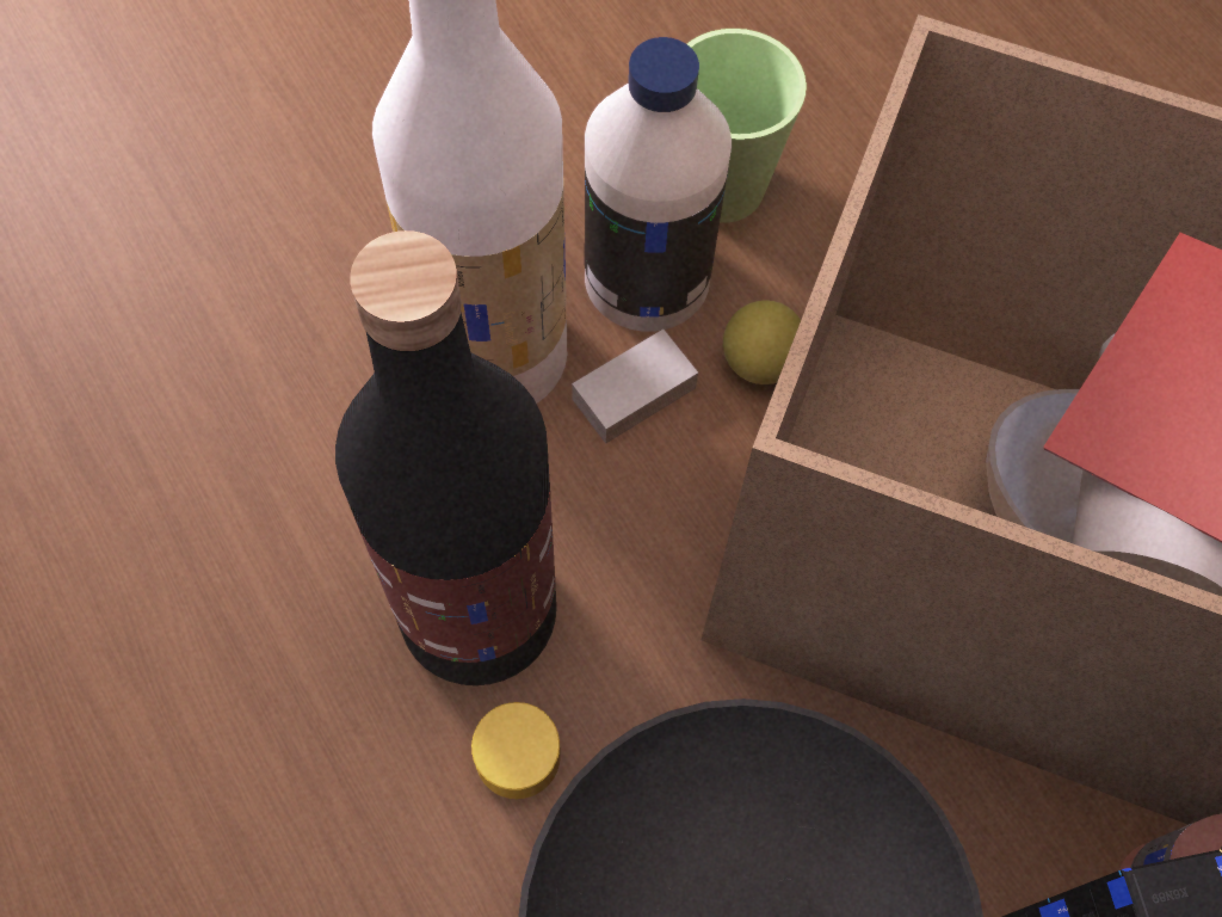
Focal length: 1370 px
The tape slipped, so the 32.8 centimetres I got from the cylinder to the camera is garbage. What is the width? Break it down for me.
Distance ≈ 61.2 cm
Edge pixels: (471, 750), (559, 750)
Size in pixels = 559 − 471 = 88 px
Actual size = distance × size in pixels / focal length = 61.2 × 88 / 1370 = 3.9 cm
